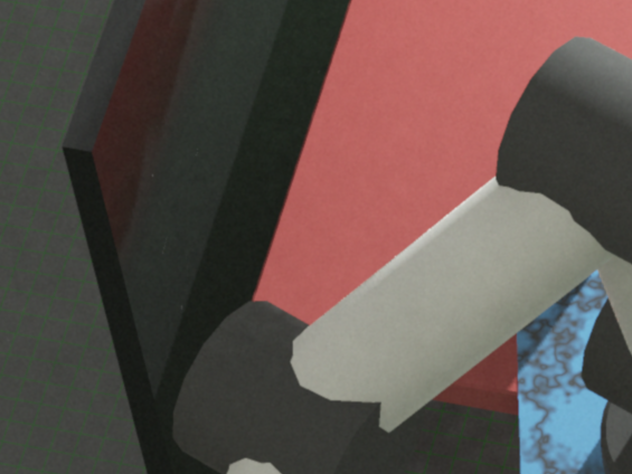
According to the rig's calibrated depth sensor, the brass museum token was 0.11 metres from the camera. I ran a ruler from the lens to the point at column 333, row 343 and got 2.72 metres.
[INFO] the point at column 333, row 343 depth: 2.72 metres.
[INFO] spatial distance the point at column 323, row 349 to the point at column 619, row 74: 0.24 metres.
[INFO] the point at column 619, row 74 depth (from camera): 2.64 metres.
